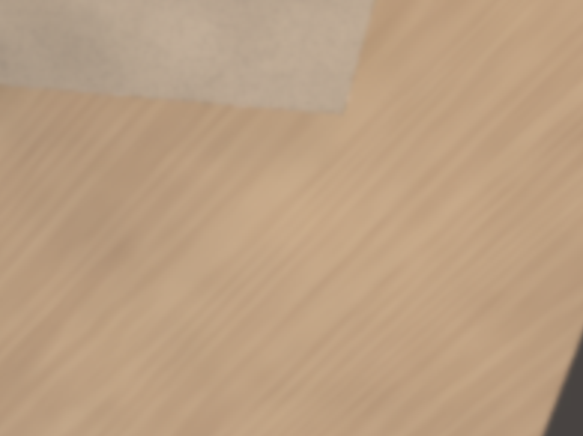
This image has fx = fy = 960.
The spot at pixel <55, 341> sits 0.461 m from the camera.
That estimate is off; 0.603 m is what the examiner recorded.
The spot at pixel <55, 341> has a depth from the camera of 0.603 m.
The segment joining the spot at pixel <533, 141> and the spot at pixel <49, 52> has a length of 0.294 m.
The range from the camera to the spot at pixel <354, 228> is 0.612 m.
